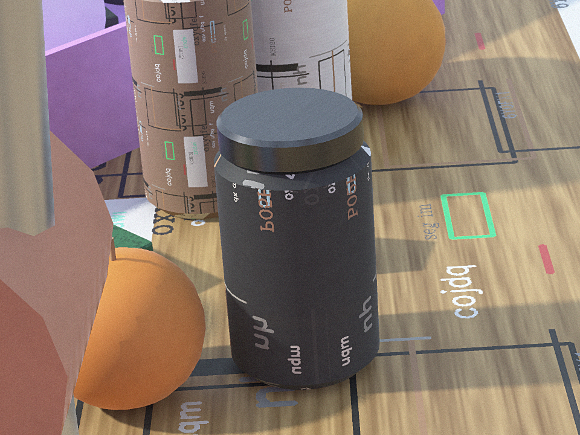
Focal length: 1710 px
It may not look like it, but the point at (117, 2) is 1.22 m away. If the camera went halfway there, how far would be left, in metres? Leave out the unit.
0.61

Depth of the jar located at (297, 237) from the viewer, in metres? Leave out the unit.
0.707

